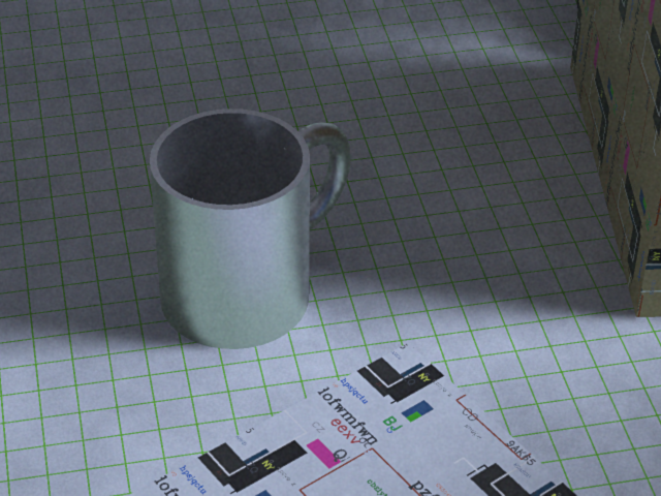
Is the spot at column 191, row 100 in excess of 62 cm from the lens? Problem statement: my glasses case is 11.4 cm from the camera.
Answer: Yes.
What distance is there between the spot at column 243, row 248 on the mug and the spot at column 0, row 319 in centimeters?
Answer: 12.7 cm.
